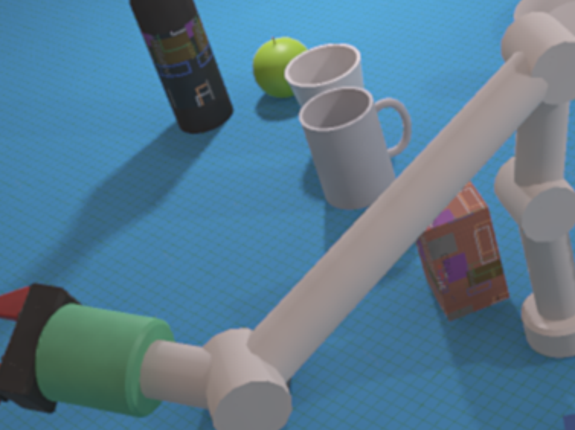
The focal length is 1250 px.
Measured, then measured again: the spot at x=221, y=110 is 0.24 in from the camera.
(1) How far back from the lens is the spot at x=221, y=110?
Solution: I think there's been a mix-up: it looks like 63.5 in, not 0.24 in.
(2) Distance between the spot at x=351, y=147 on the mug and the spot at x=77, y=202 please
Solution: 15.9 in
